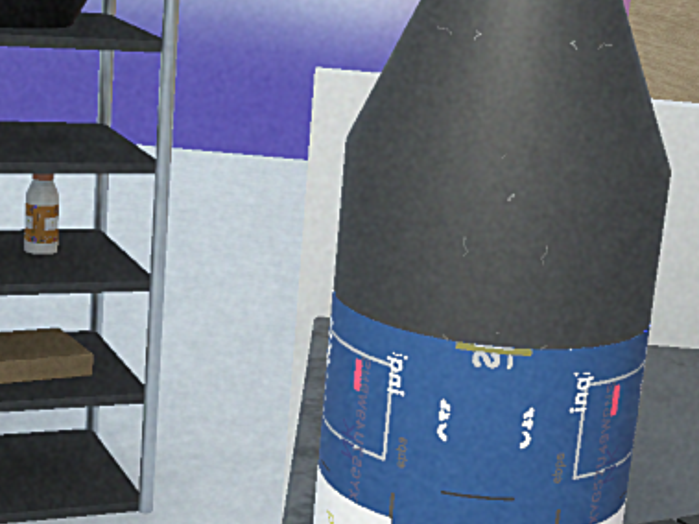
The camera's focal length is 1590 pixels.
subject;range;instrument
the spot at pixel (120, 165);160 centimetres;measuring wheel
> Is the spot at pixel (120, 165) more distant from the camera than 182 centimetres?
No
